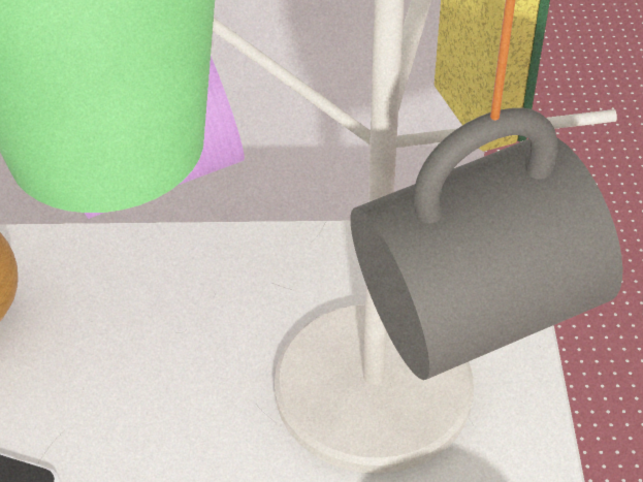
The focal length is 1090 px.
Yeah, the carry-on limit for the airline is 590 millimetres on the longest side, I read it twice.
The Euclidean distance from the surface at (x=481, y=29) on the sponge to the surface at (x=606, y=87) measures 1275 millimetres.
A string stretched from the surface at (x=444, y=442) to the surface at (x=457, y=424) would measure 14 millimetres.
